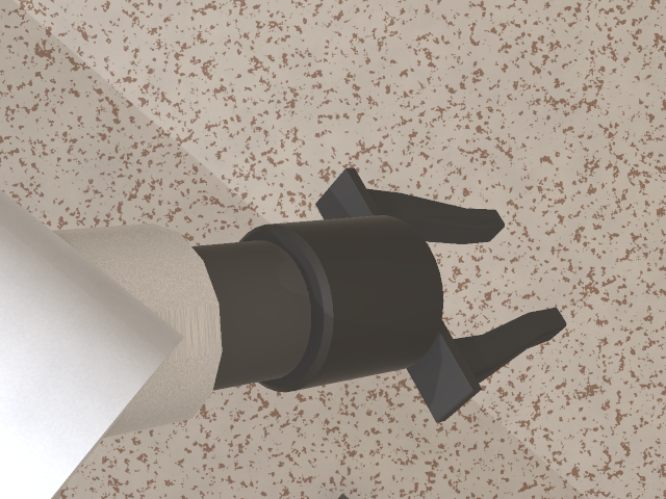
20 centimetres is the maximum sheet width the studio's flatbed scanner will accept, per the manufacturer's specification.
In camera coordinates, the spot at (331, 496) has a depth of 148.6 centimetres.
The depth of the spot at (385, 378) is 148.1 centimetres.
